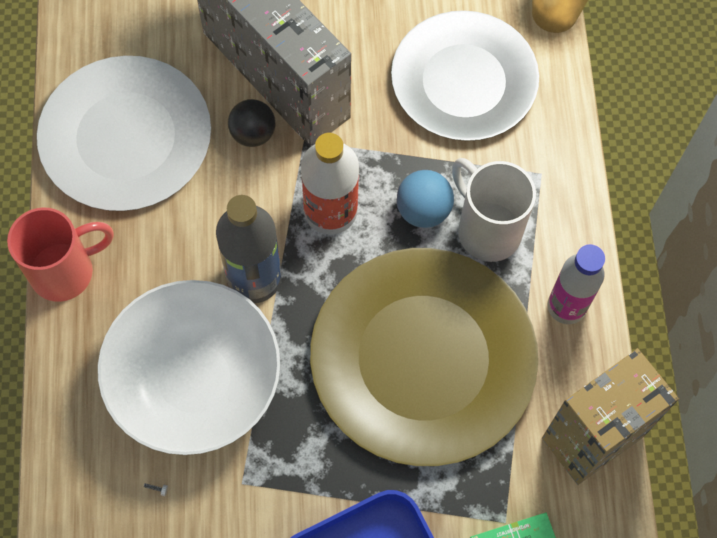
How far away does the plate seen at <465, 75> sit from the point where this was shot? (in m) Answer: The camera is 1.56 metres from the plate seen at <465, 75>.
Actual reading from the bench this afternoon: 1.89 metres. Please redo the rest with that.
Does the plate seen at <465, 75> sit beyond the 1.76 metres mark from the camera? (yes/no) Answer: Yes.
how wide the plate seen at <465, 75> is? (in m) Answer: 0.22 metres
